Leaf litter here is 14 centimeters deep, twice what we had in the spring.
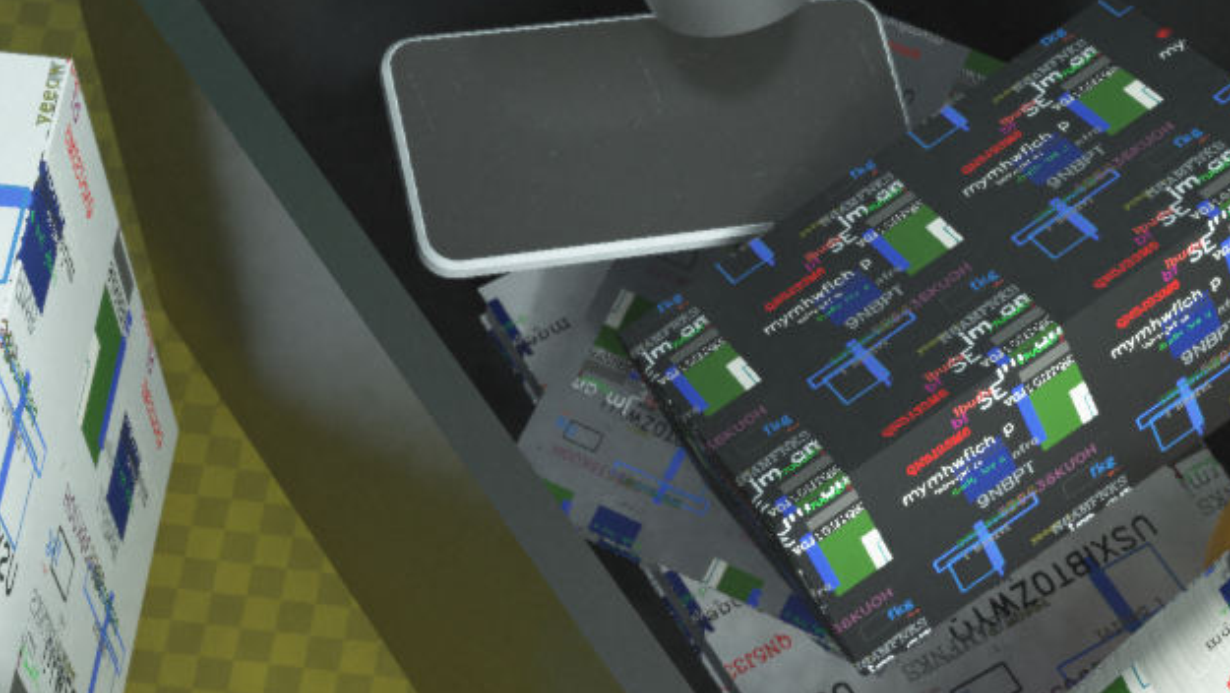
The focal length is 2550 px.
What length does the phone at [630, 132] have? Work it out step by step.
Depth: about 69.3 cm
Opposite edges: (398, 162), (902, 99)
Span in the image = sqrt((902 - 398)^2 + (162 - 99)^2) = 508 px
Actual span = depth * span in the image / focal length = 69.3 * 508 / 2550 = 13.8 cm
